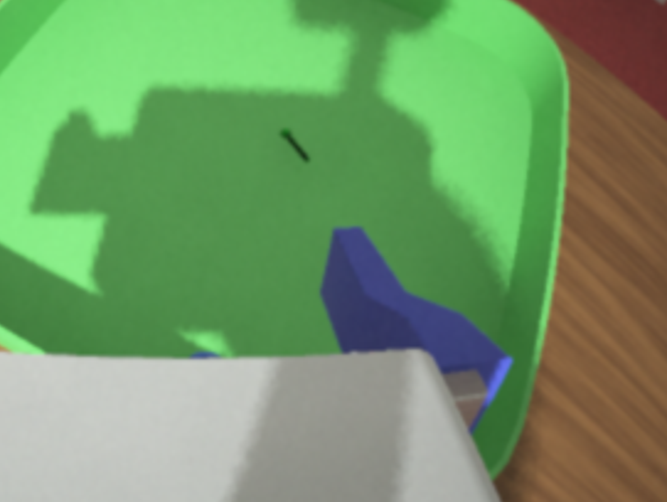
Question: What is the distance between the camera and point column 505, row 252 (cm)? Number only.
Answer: 24.7

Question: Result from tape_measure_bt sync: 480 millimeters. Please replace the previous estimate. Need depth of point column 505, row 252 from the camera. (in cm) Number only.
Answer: 48

